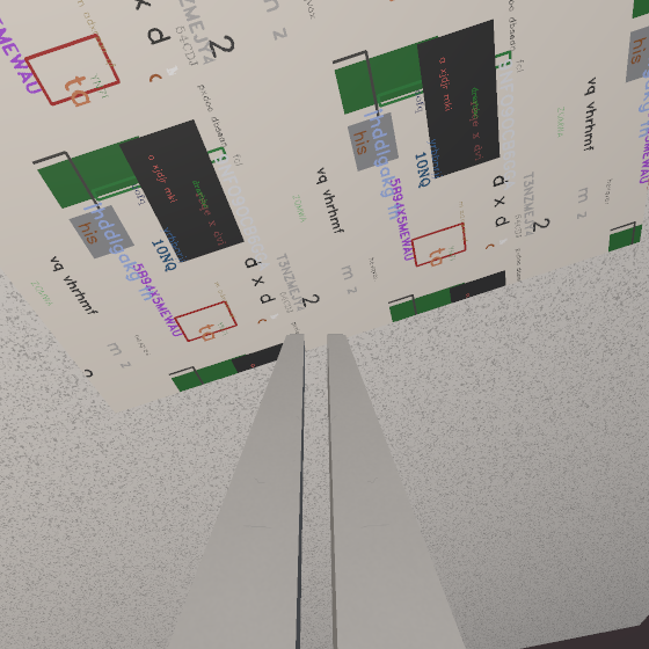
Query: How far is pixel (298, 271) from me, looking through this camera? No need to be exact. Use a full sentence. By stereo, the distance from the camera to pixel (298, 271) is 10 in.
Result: Pixel (298, 271) sits 10 in from the camera.
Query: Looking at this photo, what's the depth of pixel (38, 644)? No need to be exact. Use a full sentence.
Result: In camera coordinates, pixel (38, 644) has a depth of 16 in.
